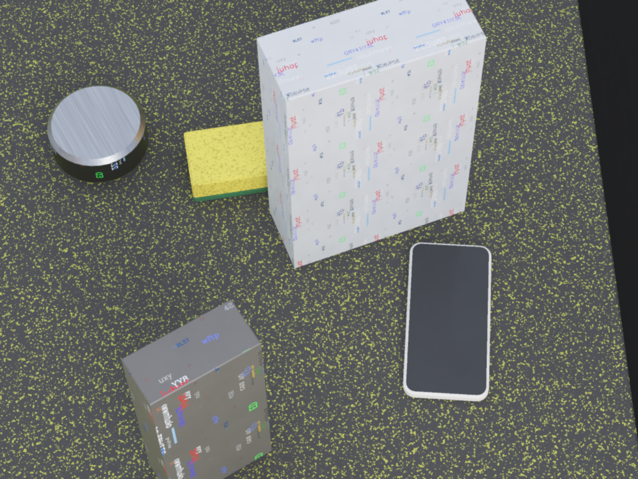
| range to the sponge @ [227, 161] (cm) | 133.2 |
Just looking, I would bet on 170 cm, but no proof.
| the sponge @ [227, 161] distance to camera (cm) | 133.2 |
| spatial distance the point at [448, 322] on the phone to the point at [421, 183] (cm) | 11.5 |
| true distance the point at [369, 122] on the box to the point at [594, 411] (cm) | 29.8 |
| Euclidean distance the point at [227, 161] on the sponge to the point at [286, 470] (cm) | 27.8 |
